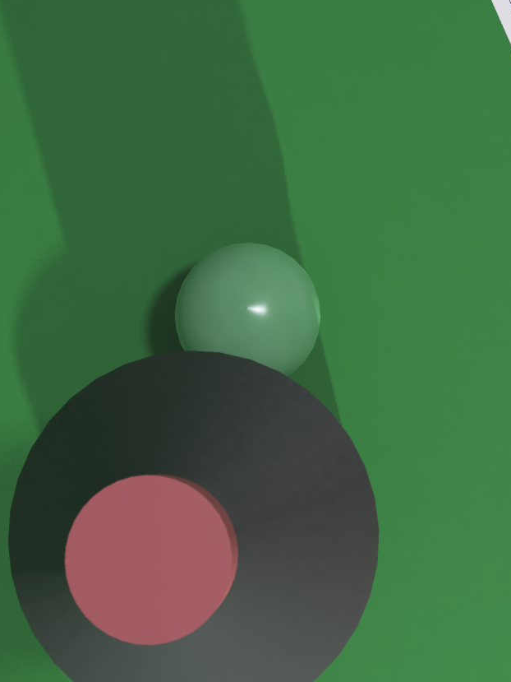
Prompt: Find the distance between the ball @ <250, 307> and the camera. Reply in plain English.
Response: The camera is 50.2 centimeters from the ball @ <250, 307>.

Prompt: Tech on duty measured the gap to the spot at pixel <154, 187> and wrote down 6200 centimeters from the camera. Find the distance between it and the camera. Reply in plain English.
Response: That 6200 centimeters doesn't fit this picture. I'd estimate 56.6 centimeters.

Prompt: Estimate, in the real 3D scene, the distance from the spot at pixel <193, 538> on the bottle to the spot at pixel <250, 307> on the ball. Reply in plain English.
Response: They're about 26.4 centimeters apart.

